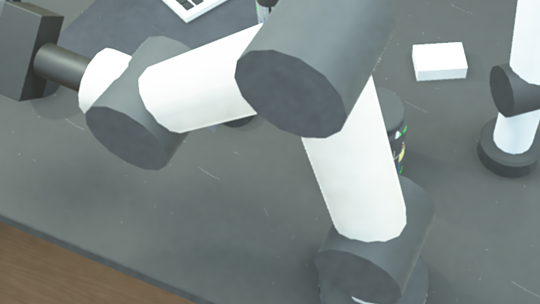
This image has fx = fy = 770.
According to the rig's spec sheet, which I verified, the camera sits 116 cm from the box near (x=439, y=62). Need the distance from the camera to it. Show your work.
Depth ≈ 116.0 cm (as stated)
So the depth is 116.0 cm.
